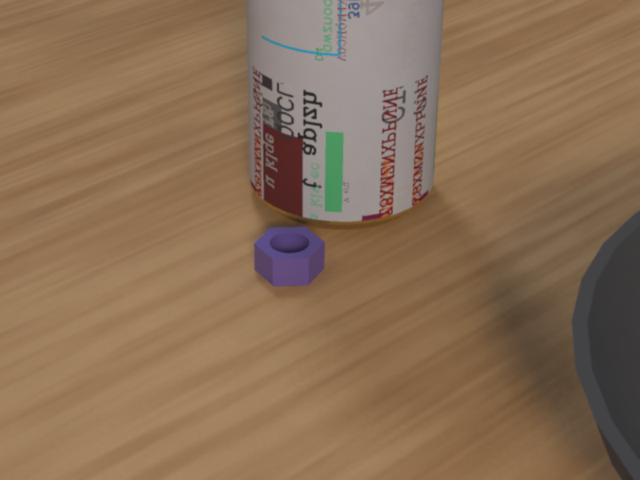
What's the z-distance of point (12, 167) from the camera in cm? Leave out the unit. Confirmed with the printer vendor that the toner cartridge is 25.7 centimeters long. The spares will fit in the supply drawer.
42.4
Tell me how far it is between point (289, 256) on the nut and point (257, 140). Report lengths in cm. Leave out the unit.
4.2
